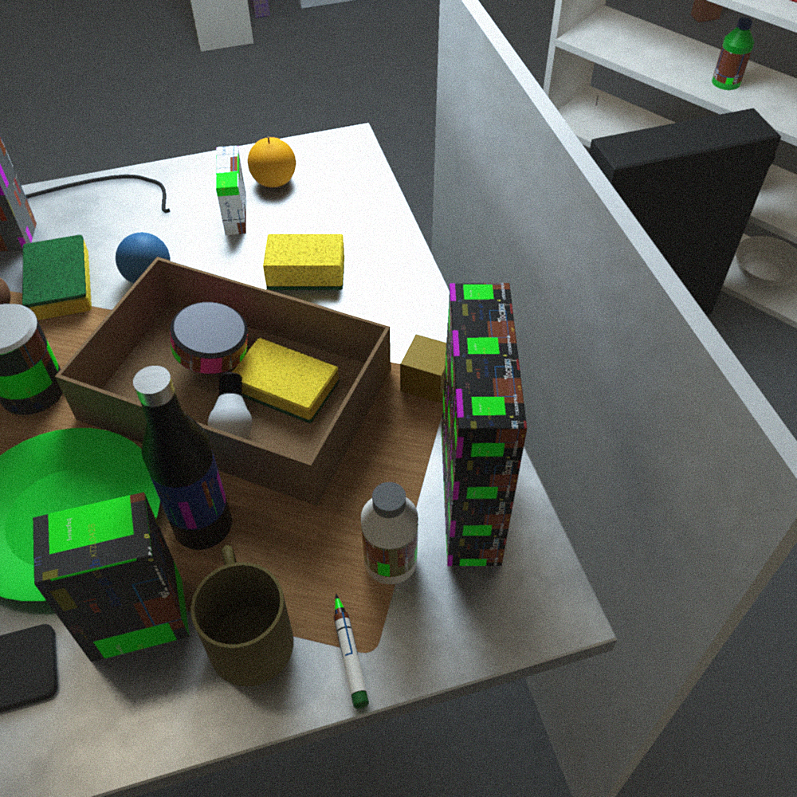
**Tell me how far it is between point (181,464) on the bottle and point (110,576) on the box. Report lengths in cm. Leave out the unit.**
11.4

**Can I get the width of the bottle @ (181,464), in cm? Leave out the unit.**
5.8

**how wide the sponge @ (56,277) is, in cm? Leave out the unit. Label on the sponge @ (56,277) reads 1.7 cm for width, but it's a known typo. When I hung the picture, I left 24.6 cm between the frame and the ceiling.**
8.1

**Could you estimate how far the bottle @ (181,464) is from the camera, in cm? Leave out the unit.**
76.3

